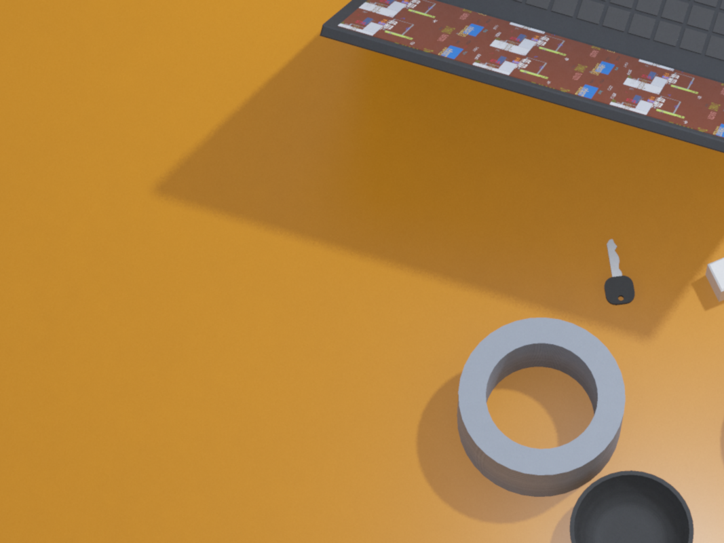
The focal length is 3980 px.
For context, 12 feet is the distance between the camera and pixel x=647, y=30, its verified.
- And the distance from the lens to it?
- 12 feet
